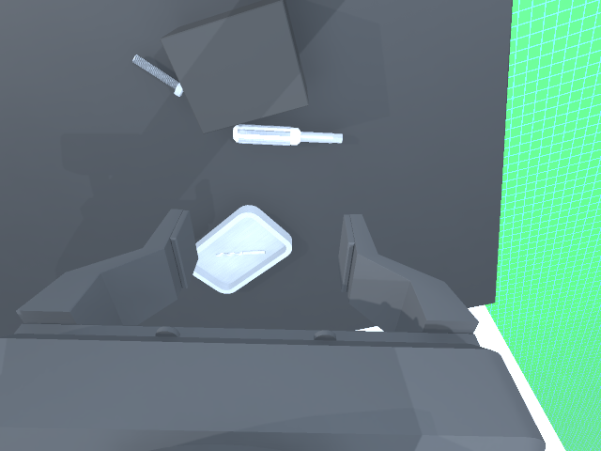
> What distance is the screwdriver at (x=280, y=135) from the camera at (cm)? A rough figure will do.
34 cm
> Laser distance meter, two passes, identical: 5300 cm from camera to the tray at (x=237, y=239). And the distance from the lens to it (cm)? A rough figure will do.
About 44 cm, going by the photo. Is 5300 cm a typo?
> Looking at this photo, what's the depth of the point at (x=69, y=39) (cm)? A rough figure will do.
30 cm
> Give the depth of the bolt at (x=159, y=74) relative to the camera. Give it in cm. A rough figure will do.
31 cm
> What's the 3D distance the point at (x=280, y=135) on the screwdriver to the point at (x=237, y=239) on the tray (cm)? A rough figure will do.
15 cm
